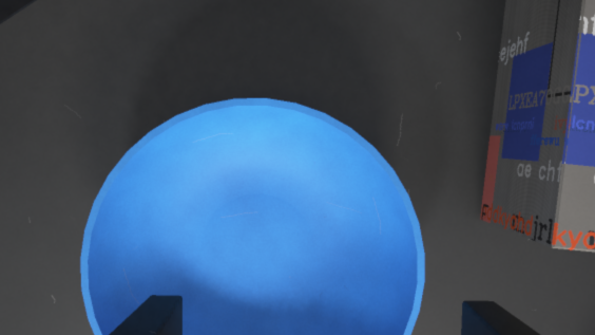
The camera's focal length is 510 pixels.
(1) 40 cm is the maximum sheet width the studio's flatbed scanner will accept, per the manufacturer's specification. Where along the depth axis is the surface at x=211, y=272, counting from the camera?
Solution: 25.5 cm
